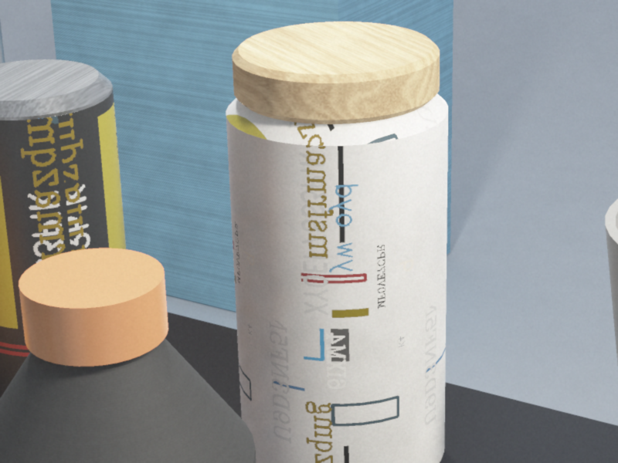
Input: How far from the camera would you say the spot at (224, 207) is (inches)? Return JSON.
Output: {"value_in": 80.7}
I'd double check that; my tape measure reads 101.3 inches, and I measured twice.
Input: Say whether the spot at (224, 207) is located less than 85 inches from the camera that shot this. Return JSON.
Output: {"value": false}
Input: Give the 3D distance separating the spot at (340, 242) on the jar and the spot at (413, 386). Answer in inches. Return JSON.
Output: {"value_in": 2.9}
